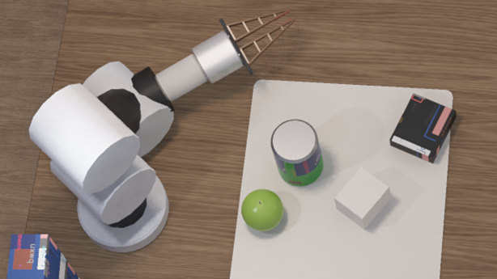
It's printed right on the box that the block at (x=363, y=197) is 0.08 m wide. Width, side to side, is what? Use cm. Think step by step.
True size ≈ 8.0 cm (your figure)
No estimate is needed, so the answer is 8.0 cm.
